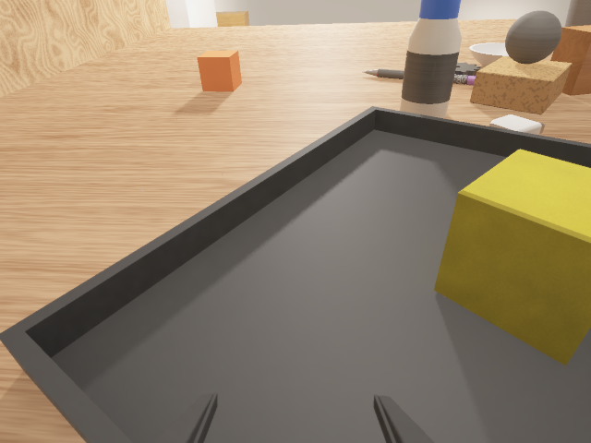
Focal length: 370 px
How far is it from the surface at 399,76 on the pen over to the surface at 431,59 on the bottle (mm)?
147mm
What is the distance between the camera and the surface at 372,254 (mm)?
179mm
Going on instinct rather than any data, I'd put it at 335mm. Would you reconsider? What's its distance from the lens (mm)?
179mm
